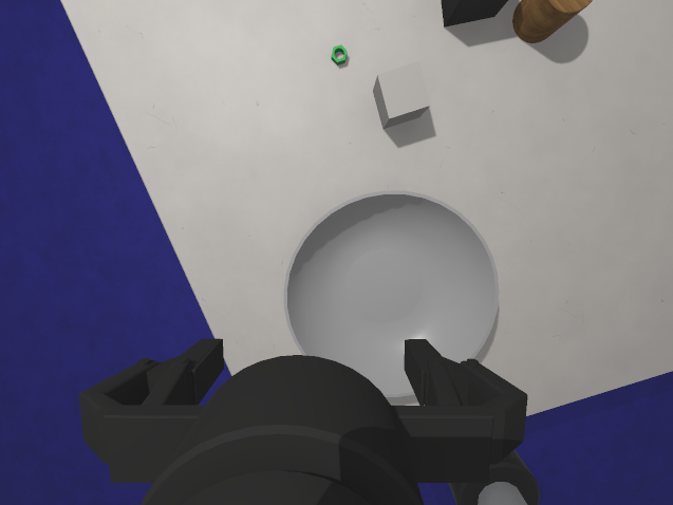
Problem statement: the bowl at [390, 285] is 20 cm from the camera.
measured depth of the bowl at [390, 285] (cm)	20
